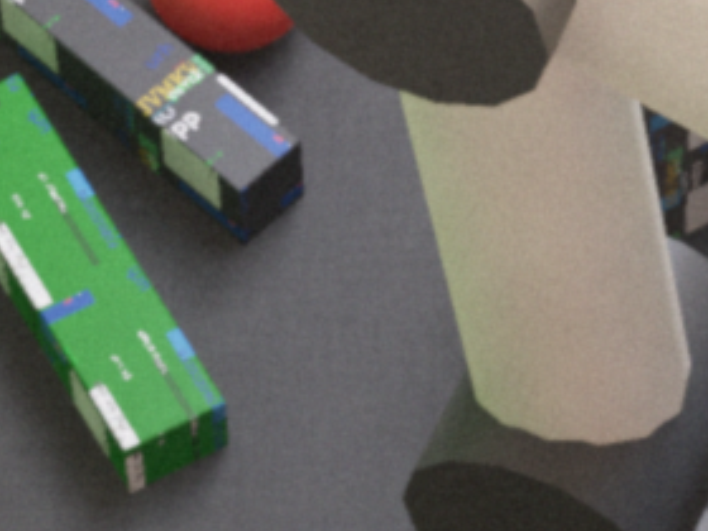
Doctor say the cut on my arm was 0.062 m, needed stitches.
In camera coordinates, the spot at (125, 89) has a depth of 2.51 m.
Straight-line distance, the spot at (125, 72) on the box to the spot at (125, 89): 0.01 m.
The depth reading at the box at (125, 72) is 2.52 m.
